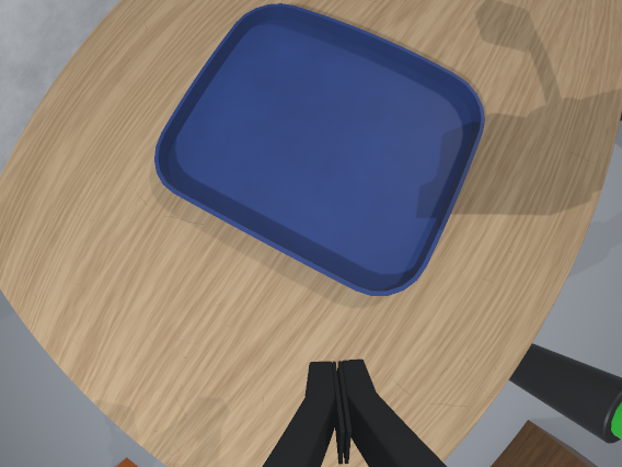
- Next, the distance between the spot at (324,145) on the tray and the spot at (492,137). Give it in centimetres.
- 18 cm
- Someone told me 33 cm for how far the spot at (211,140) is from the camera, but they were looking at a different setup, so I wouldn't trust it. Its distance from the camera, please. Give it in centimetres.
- 31.3 cm
